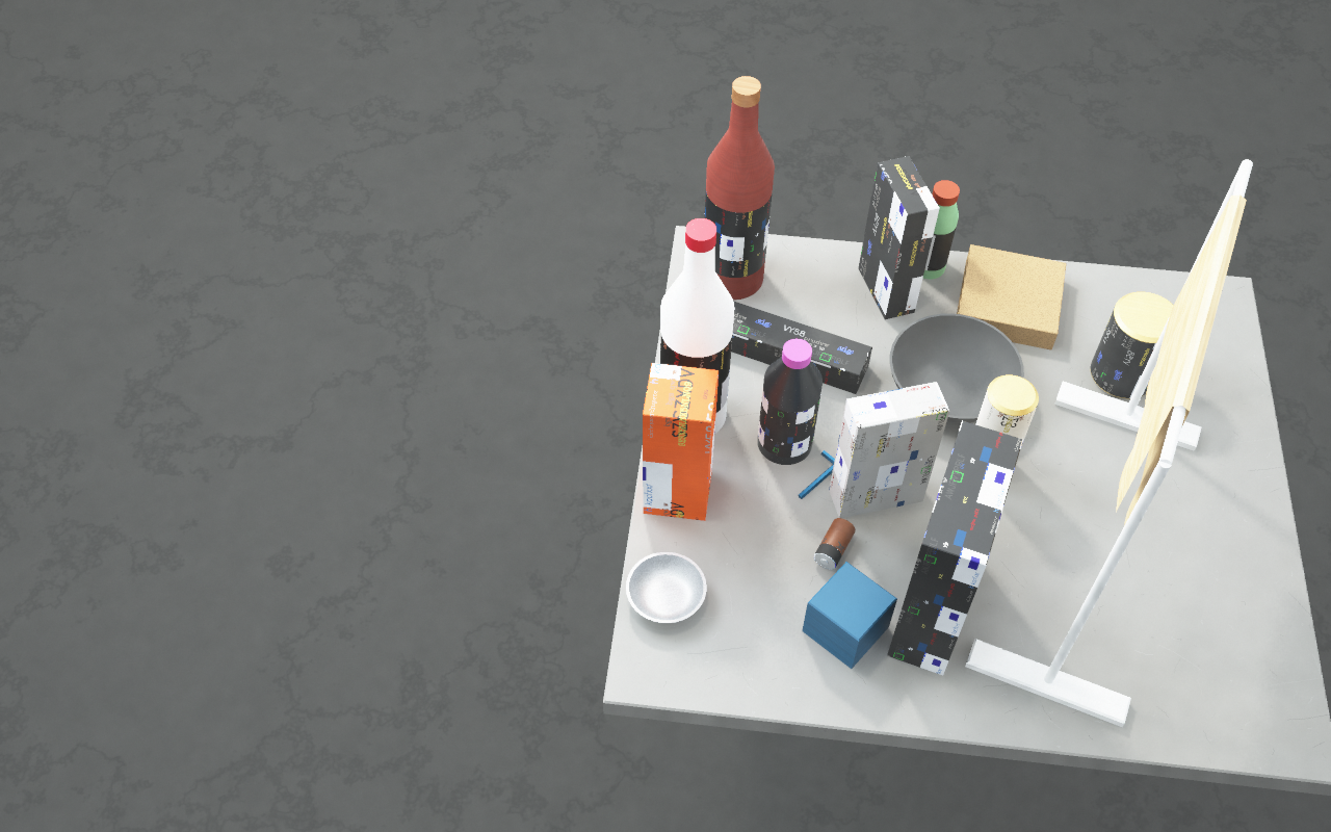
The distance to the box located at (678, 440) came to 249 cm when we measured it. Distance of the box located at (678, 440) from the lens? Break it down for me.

Depth = 249.0 cm (given)
Answer: 249.0 cm
